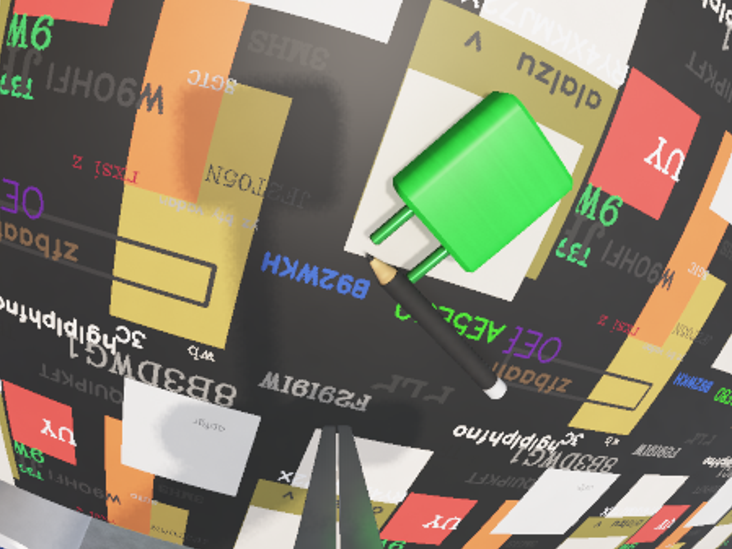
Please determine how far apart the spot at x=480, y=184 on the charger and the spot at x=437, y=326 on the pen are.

about 57 mm

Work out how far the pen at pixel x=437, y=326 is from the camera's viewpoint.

about 167 mm

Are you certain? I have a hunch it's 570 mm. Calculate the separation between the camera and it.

about 167 mm

